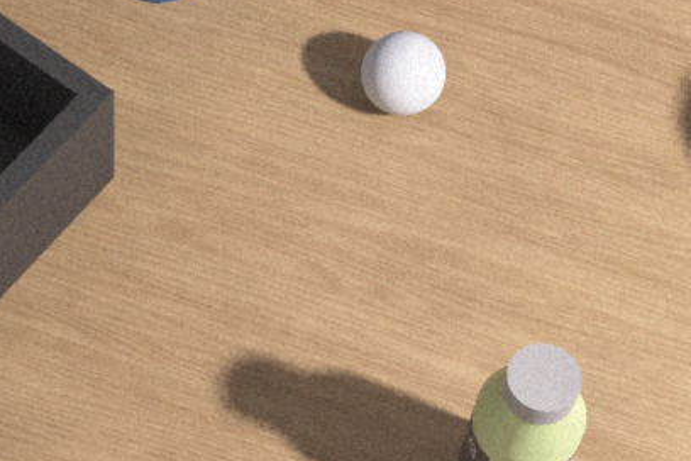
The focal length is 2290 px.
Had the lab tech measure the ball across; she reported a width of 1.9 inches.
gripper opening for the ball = 1.9 inches
